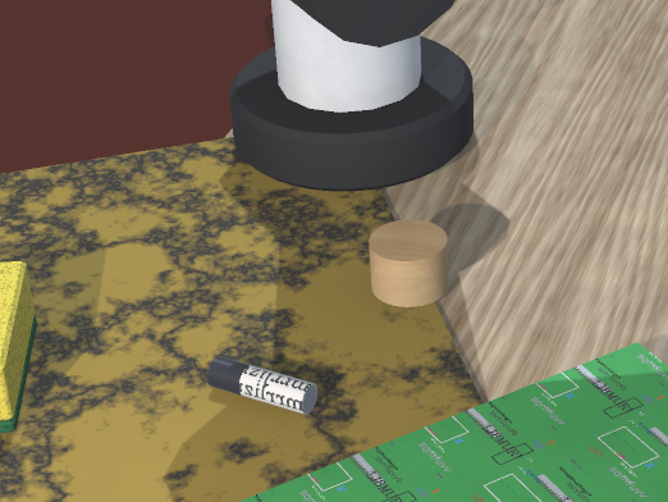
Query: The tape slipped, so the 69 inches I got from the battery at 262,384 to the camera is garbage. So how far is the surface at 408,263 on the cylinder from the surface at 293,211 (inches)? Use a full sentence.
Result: In the real scene, the surface at 408,263 on the cylinder and the surface at 293,211 are separated by 4.5 inches, point to point.
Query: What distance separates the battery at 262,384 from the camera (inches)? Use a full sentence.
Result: Measured from the camera, the battery at 262,384 is 31.6 inches away.
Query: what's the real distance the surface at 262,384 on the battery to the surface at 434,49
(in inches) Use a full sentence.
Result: The surface at 262,384 on the battery and the surface at 434,49 are 11.6 inches apart.
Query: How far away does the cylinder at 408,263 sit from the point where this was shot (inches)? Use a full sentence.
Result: The z-distance from the camera to the cylinder at 408,263 is 33.7 inches.
